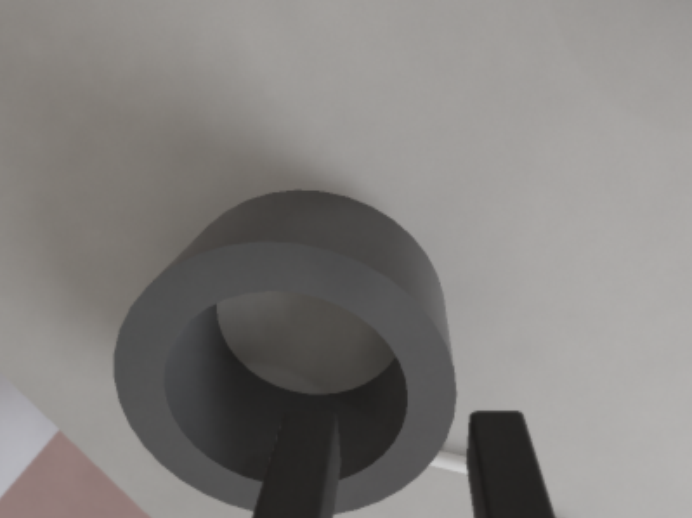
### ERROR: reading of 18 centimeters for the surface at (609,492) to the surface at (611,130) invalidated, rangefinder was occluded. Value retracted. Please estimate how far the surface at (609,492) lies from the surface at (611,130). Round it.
17 centimeters

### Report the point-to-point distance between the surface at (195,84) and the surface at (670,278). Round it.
18 centimeters

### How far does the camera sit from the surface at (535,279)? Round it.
19 centimeters

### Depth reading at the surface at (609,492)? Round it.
23 centimeters

